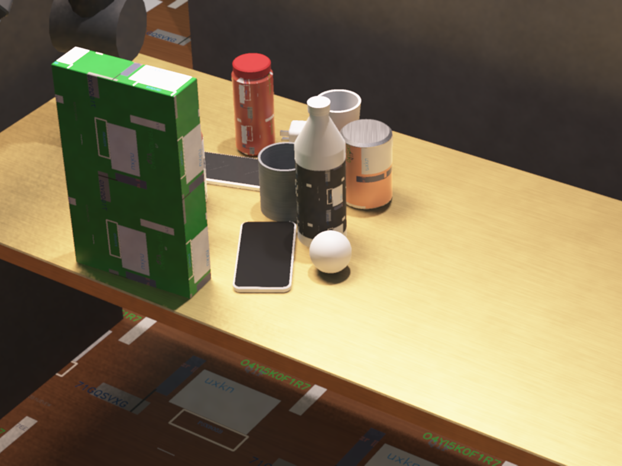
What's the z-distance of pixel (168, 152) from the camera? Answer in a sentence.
Relative to the camera, pixel (168, 152) sits at a depth of 2.13 meters.
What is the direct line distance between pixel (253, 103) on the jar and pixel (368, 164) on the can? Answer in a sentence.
The segment joining pixel (253, 103) on the jar and pixel (368, 164) on the can has a length of 0.22 meters.
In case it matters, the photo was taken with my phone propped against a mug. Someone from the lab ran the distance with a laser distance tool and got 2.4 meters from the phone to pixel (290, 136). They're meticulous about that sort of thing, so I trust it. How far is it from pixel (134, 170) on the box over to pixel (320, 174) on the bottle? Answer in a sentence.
Measured in 3D, the distance from pixel (134, 170) on the box to pixel (320, 174) on the bottle is 0.24 meters.
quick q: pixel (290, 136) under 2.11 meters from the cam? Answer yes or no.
no
